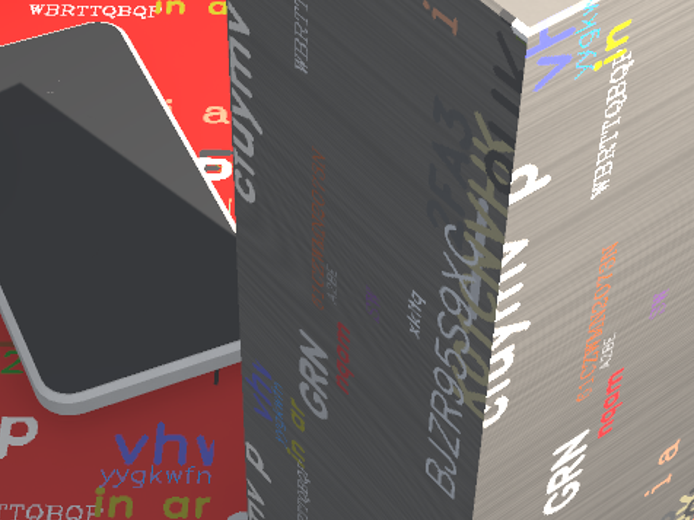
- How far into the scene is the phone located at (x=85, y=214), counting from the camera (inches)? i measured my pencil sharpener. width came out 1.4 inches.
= 20.3
